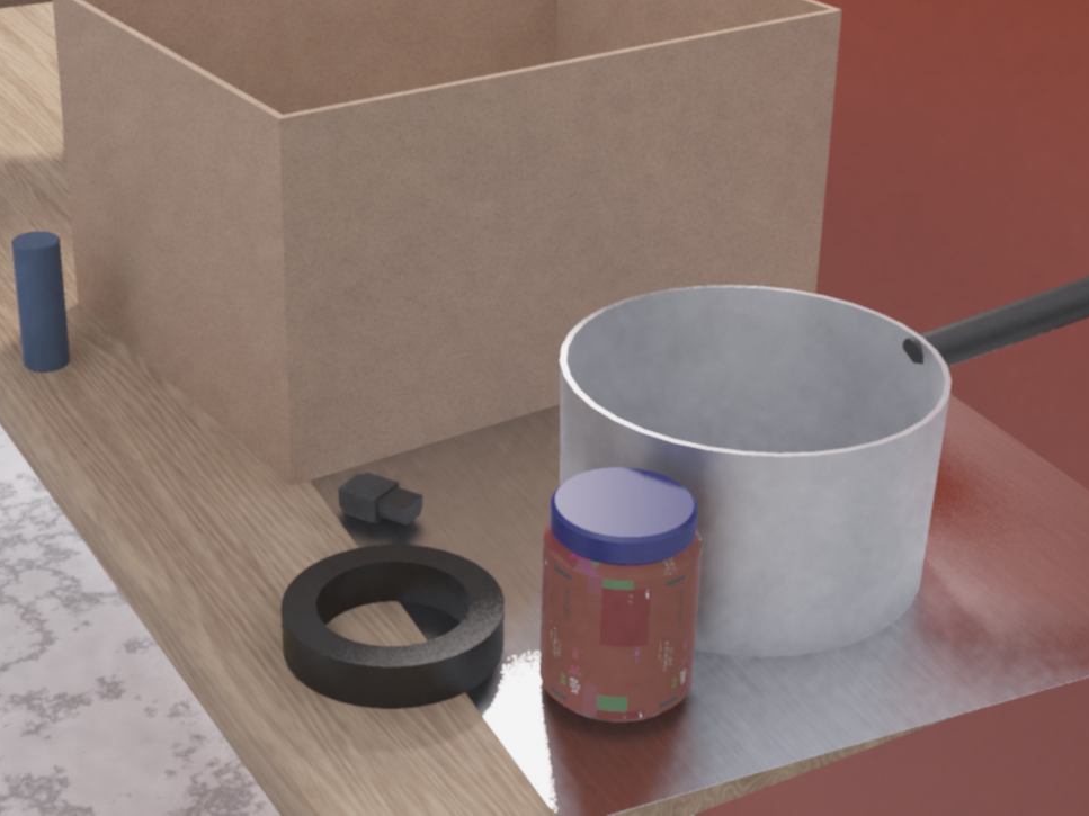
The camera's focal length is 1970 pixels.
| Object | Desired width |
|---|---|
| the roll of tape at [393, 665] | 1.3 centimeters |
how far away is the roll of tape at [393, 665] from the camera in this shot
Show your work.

True span ~ 10.7 cm
Opposite edges: (282, 626), (503, 626)
Apparent span = 503 - 282 = 221 px
Depth = focal length * true span / apparent span = 1970 * 10.7 / 221 = 95.4 cm
